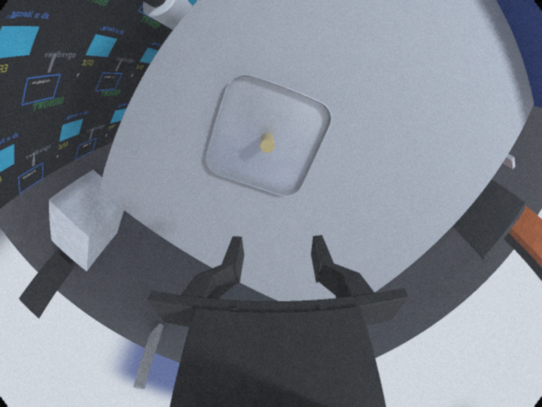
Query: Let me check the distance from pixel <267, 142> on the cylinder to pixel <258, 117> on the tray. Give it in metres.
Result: 0.086
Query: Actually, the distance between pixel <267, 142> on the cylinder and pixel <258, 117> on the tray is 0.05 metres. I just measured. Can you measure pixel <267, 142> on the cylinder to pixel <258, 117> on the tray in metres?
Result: 0.05
